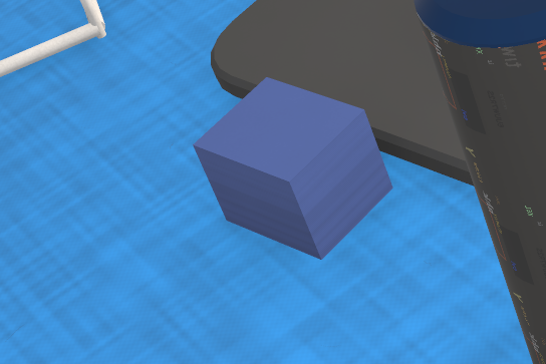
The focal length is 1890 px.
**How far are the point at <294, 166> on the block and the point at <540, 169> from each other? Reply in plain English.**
13.9 centimetres or so.

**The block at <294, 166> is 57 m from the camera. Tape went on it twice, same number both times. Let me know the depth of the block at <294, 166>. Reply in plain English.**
About 57 centimetres, going by the photo. Is 57 m a typo?

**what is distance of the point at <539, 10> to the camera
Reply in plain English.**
Its depth is about 41.8 centimetres.

